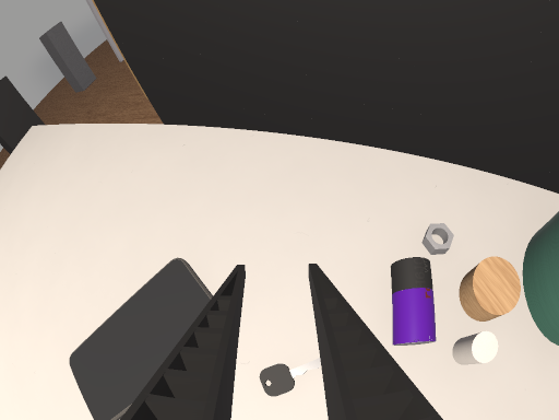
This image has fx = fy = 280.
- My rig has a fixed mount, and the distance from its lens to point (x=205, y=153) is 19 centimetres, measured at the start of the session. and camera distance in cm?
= 19
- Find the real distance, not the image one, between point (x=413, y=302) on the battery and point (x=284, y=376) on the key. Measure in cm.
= 6.3
